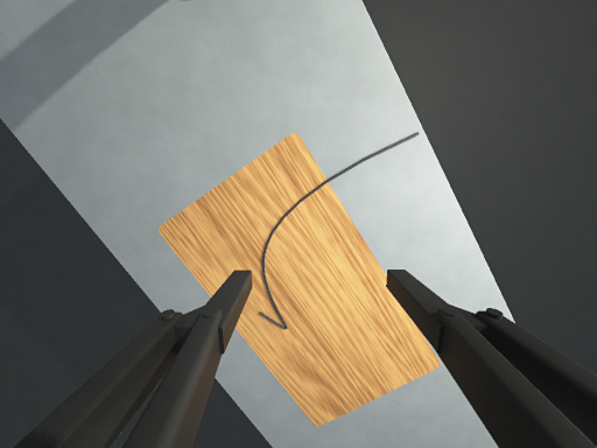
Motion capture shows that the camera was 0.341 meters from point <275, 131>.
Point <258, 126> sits 0.34 meters from the camera.
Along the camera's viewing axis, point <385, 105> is 0.332 meters out.
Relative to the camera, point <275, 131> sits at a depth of 0.341 meters.
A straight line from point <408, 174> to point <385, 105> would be 0.105 meters long.
